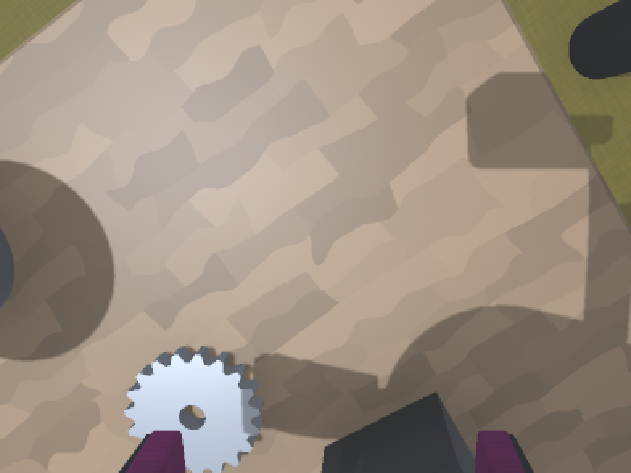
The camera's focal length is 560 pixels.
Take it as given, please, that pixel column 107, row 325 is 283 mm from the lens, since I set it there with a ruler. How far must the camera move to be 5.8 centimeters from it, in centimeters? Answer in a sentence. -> That comes to 22.5 centimeters.
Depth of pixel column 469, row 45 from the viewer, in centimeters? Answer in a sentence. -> It's 24.8 centimeters away.
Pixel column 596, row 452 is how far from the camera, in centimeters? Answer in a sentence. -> The depth is 27.4 centimeters.
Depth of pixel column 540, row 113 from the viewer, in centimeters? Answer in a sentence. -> It's 25 centimeters away.
